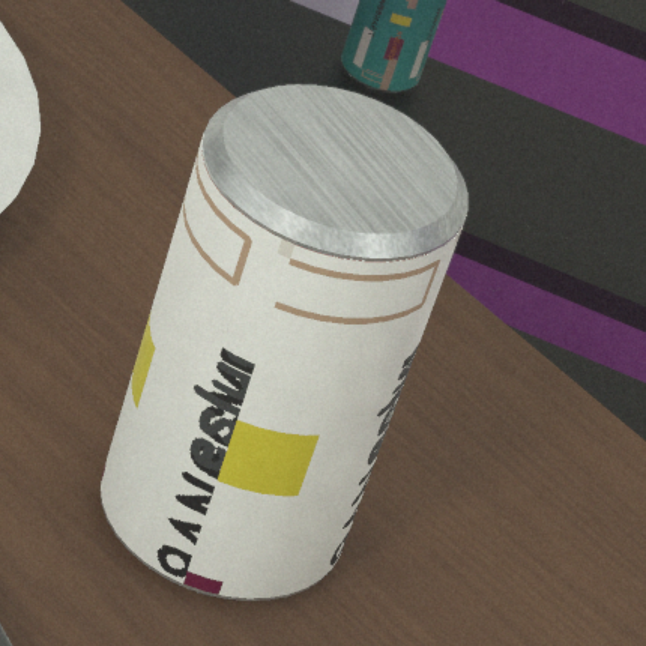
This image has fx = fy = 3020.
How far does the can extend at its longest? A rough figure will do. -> ~5 inches
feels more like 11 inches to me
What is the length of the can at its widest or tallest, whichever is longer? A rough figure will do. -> ~5 inches
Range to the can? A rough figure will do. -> ~28 inches
